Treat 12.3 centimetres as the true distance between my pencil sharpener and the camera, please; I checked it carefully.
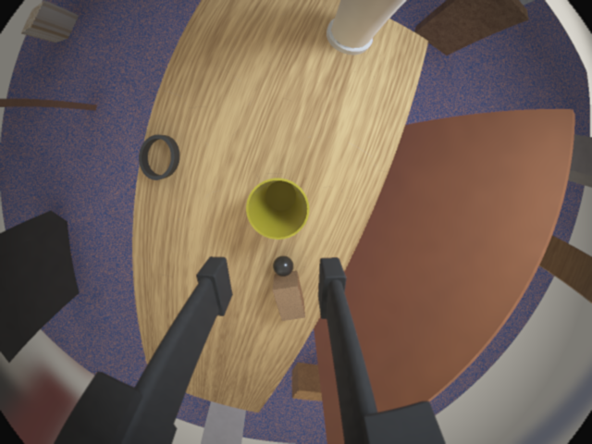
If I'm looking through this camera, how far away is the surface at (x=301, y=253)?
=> ~44.9 centimetres
